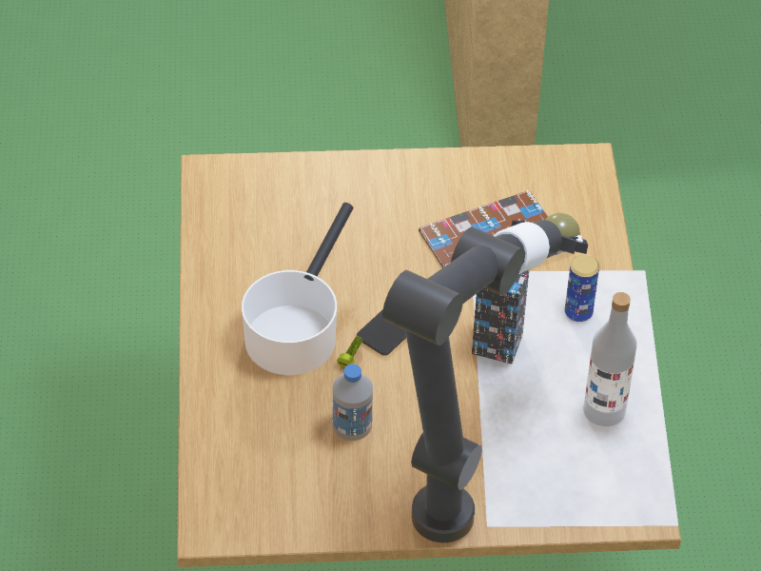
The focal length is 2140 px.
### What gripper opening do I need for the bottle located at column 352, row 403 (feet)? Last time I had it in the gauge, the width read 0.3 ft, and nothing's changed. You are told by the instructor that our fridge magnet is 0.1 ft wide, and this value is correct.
0.3 ft.

